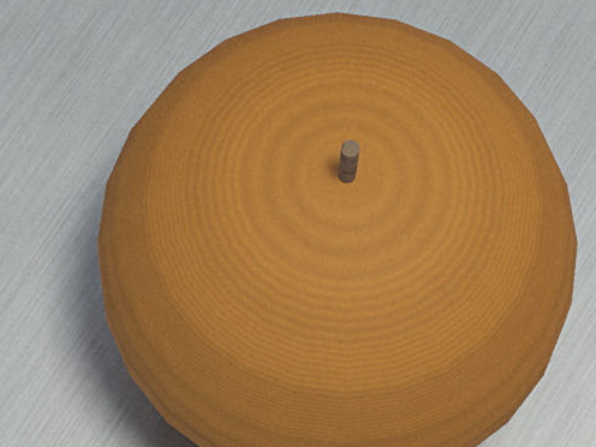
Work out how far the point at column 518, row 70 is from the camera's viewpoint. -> 21.2 inches
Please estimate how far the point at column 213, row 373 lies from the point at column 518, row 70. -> 3.8 inches
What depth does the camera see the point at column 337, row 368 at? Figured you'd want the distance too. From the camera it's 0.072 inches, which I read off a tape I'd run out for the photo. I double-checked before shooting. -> About 18.2 inches, going by the photo. Is 0.072 inches a typo?
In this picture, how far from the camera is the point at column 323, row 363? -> 18.2 inches
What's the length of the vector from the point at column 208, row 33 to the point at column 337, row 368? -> 3.7 inches
